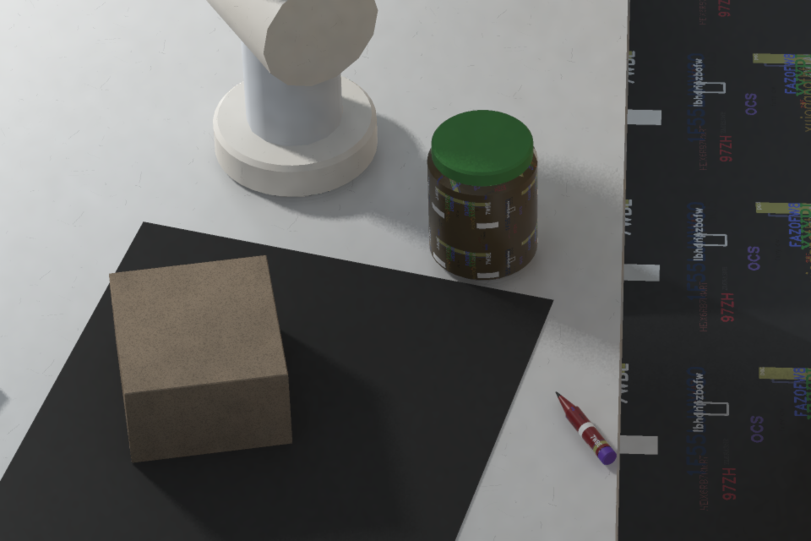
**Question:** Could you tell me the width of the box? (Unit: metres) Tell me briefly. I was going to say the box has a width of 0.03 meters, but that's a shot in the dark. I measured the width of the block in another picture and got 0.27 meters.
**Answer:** About 0.13 meters across.

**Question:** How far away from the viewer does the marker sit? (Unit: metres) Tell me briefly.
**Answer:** 2.73 meters.

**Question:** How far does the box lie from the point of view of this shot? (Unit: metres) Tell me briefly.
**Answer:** I'd estimate 2.7 meters.

